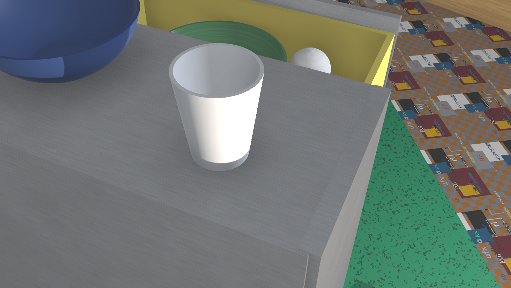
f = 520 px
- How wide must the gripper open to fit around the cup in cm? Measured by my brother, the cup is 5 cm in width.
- 5 cm
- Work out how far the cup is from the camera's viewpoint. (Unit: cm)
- 29.8 cm
